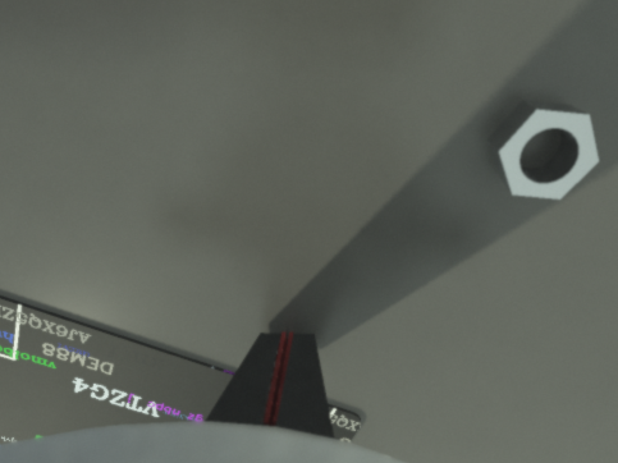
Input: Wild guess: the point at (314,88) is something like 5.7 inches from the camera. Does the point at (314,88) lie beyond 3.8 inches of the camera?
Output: no
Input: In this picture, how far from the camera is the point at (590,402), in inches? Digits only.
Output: 3.6
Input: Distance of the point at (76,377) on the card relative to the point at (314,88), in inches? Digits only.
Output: 3.2
